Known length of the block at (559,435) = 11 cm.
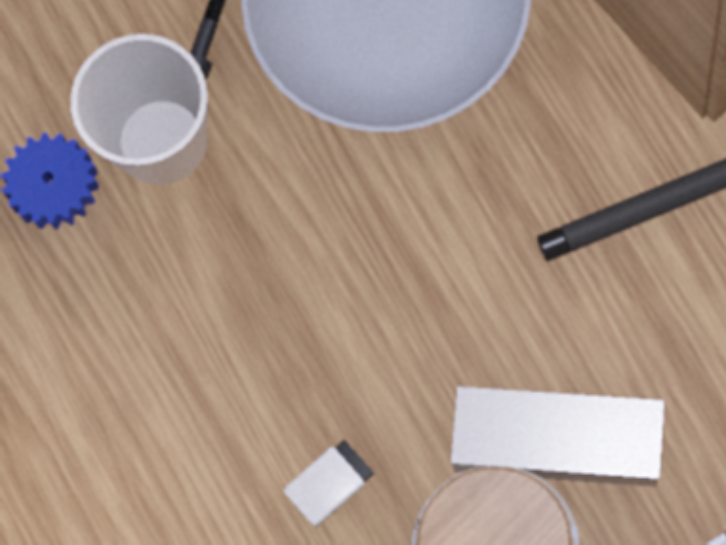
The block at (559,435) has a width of 4 cm.
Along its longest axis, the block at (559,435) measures 11 cm.
